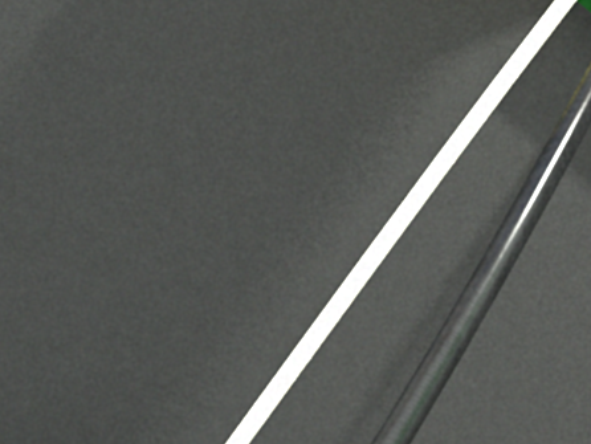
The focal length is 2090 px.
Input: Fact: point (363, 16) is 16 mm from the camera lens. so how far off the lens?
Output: It looks closer to 758 mm, so I'd double-check that 16 mm.
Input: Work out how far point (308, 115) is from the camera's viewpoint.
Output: Point (308, 115) sits about 752 mm away.
